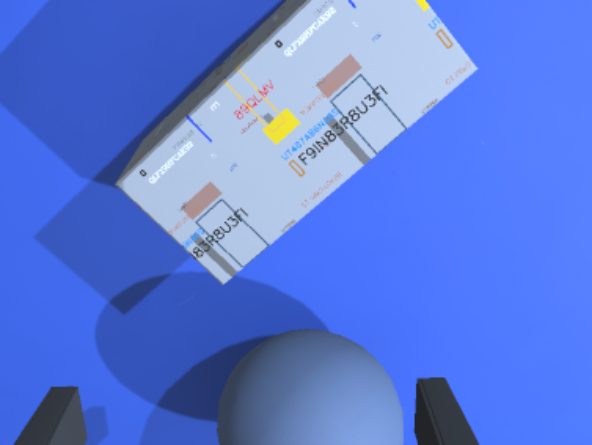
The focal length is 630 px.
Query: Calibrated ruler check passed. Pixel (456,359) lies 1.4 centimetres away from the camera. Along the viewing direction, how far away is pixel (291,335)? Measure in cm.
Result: 23.6 centimetres
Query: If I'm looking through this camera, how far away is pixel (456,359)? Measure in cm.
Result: I think there's been a mix-up: it looks like 27.6 centimetres, not 1.4 centimetres.
